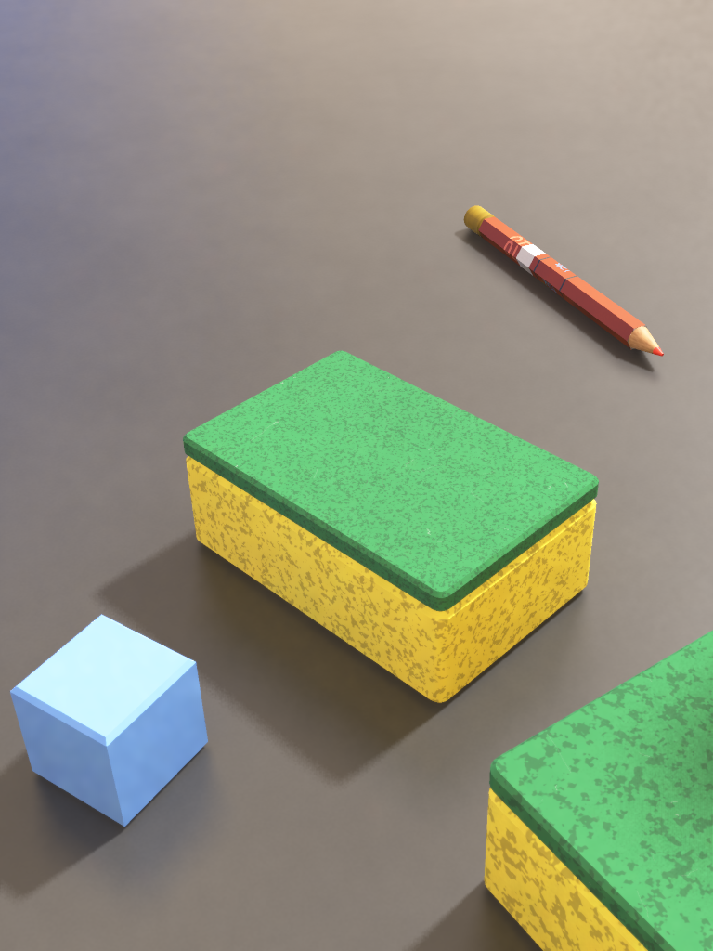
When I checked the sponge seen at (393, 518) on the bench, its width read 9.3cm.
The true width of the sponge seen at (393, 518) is 9.3cm.
